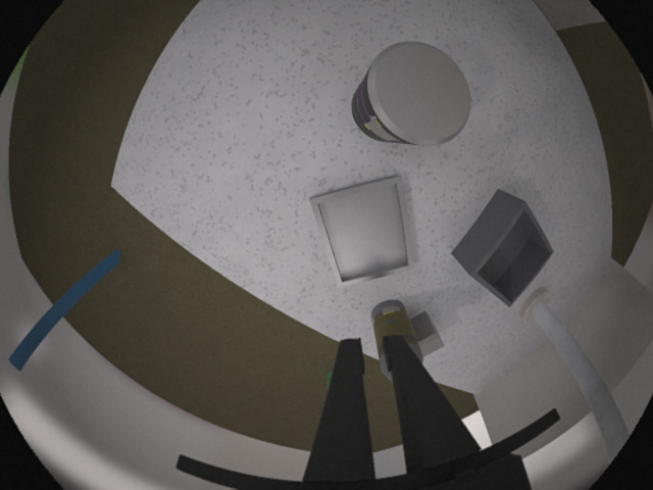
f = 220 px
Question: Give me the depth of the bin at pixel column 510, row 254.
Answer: Close to 27.8 centimetres.

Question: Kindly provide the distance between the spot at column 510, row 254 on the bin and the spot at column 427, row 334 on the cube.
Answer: Estimated: 19.2 centimetres.

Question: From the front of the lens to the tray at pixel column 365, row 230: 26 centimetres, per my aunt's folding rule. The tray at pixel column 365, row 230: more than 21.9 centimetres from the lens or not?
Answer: Yes.

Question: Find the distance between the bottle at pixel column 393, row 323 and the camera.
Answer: 27.1 centimetres from the camera.

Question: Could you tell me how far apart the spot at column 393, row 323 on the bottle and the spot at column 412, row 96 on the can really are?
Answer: 25.5 centimetres

